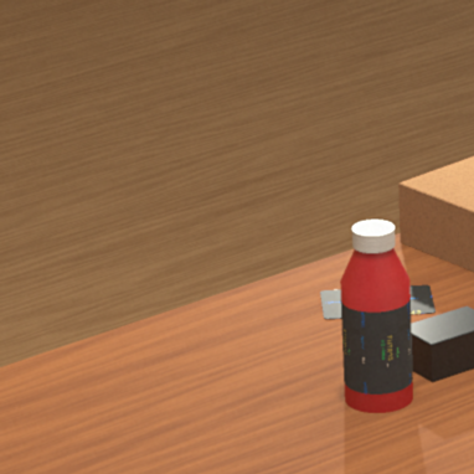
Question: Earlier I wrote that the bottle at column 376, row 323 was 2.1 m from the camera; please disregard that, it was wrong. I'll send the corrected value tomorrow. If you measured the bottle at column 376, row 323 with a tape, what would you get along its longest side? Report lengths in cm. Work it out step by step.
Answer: Depth ≈ 210.9 cm
Edge pixels: (373, 220), (379, 412)
Size in the image = sqrt((379 - 373)^2 + (412 - 220)^2) = 192 px
Focal length ≈ 2980 px
Real size = depth * size in the image / focal length = 210.9 * 192 / 2980 = 13.6 cm
